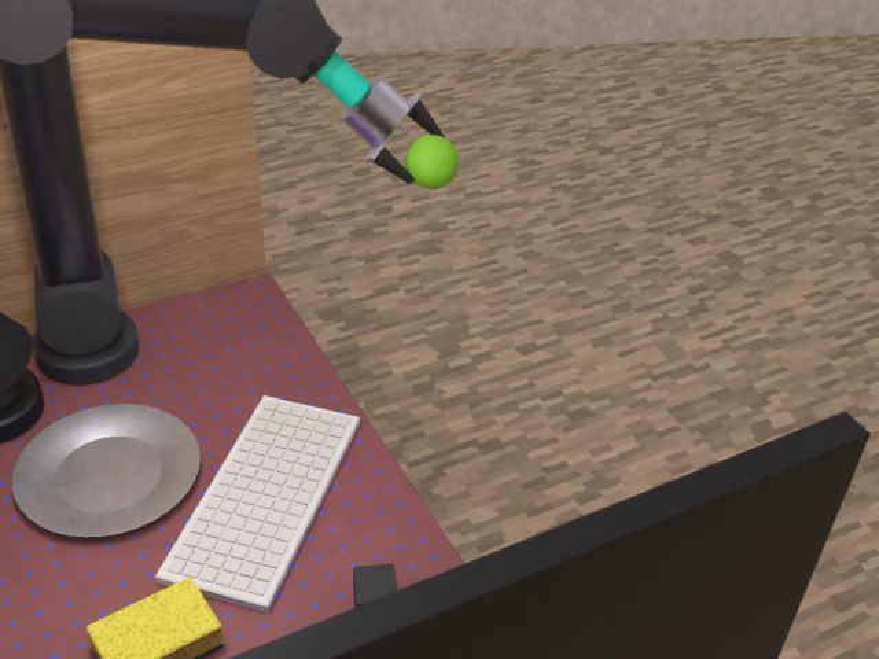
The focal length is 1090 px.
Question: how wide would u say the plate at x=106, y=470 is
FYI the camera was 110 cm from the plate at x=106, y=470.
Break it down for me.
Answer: Distance = 110.0 cm (as stated)
Edge pixels: (13, 485), (199, 454)
Size in the image = sqrt((199 - 13)^2 + (485 - 454)^2) = 189 px
Real size = distance * size in the image / focal length = 110.0 * 189 / 1090 = 19.1 cm
